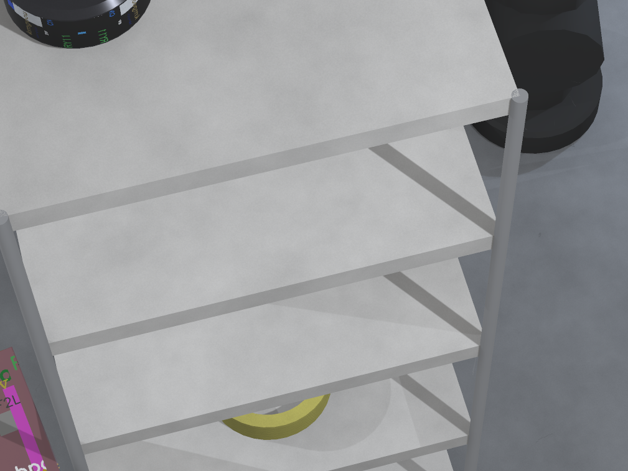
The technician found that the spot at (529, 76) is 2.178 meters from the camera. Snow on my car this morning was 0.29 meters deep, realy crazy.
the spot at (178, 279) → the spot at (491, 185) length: 0.819 meters.
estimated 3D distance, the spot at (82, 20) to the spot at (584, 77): 0.943 meters.
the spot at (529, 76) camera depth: 2.178 meters.
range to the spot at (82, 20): 1.361 meters.
